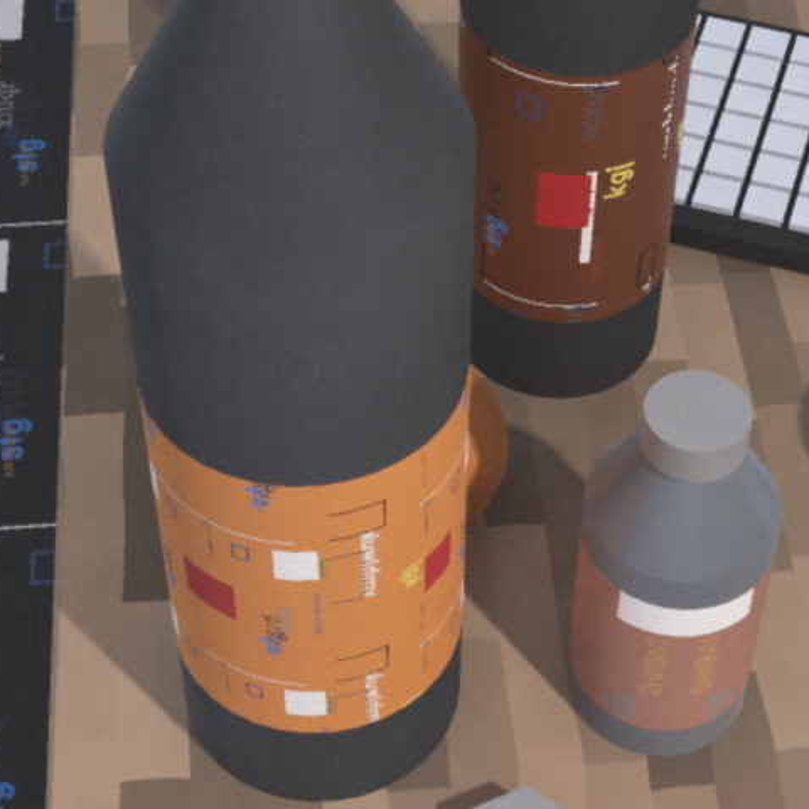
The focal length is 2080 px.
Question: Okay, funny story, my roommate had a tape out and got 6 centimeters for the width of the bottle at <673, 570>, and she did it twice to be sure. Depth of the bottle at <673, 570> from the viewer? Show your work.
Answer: Real span = 6.0 cm (from the question)
Edges: (578, 552), (769, 572)
Span in the image = √((769 - 578)² + (572 - 552)²) = 192 px
Depth = focal length × real span / span in the image = 2080 × 6.0 / 192 = 65.0 cm
